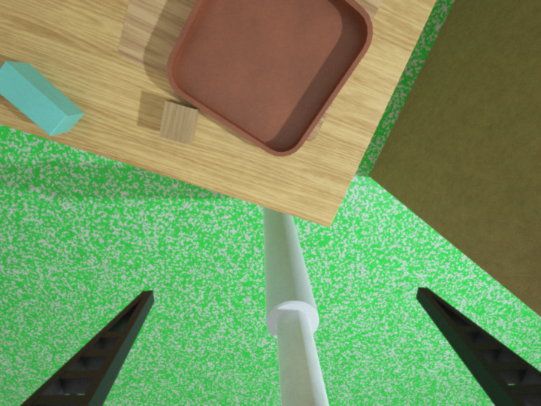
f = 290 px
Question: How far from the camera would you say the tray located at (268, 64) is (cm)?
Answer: 36.6 cm.

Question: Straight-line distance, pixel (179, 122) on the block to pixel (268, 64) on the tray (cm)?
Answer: 13.2 cm.

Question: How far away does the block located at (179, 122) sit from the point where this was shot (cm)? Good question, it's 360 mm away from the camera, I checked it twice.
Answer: 36 cm.

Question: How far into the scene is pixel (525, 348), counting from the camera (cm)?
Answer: 150.8 cm.

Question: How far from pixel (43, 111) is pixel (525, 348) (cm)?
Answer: 213.1 cm.

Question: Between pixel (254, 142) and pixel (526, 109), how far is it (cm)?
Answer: 56.4 cm.

